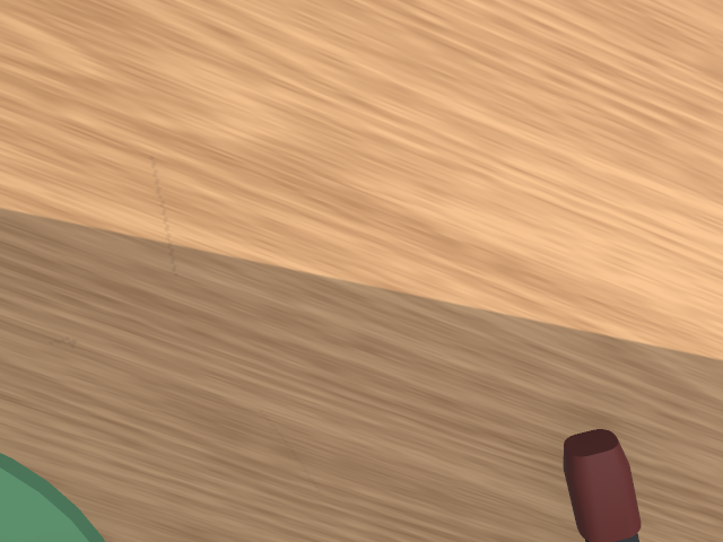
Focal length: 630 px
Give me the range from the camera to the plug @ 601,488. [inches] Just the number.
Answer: 5.1
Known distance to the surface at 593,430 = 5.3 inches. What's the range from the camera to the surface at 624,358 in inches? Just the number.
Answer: 5.2
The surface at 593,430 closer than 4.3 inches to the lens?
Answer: no
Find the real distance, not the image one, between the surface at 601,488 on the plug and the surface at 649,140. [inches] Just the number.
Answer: 2.8
